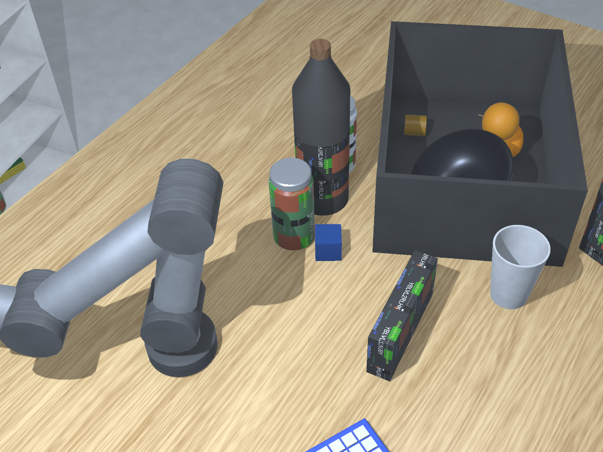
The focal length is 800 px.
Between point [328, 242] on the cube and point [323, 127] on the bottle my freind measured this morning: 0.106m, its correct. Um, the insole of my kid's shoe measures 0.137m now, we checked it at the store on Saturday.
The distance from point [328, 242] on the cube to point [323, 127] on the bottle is 0.106m.
